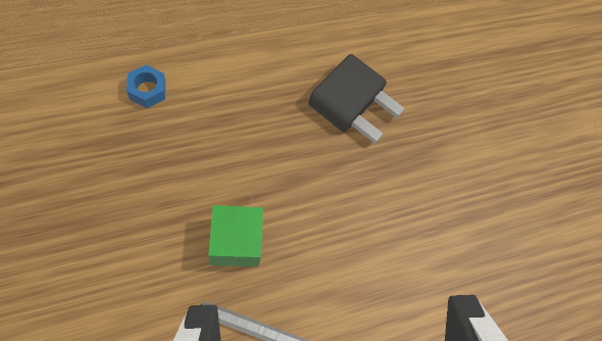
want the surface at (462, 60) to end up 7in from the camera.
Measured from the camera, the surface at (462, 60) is 13in away.
